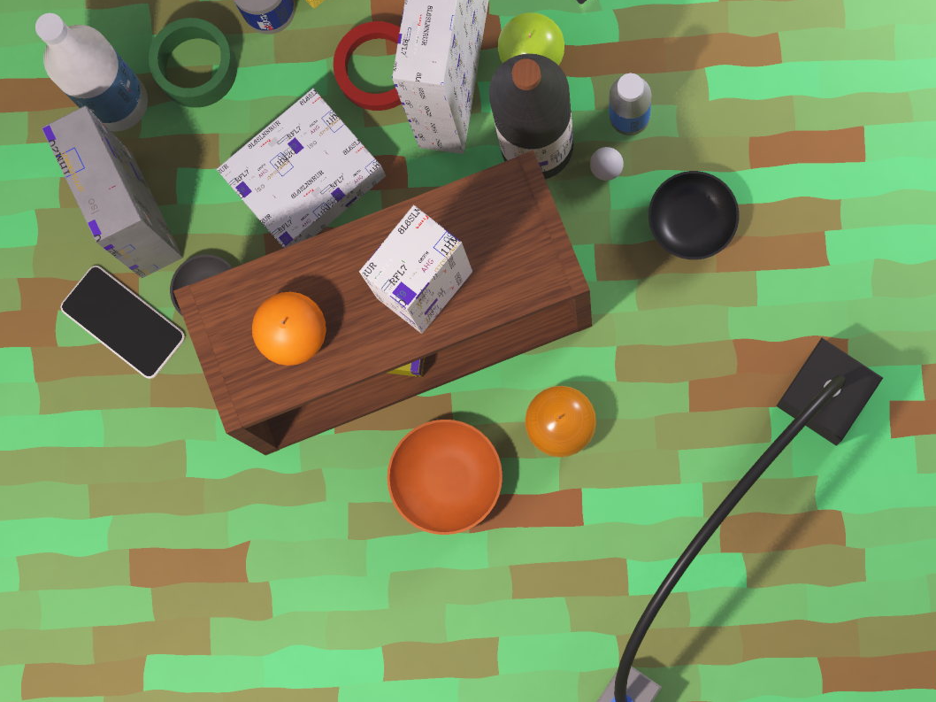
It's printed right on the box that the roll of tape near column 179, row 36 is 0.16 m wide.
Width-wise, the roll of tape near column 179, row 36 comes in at 0.16 m.
